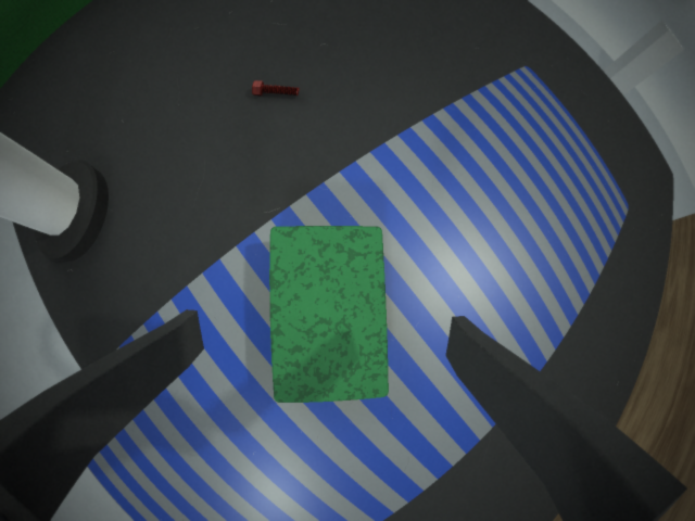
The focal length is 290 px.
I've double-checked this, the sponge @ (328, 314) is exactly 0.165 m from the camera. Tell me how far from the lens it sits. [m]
0.165 m
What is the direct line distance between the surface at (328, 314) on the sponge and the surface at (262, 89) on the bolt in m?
0.194 m
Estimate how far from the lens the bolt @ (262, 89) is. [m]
0.215 m
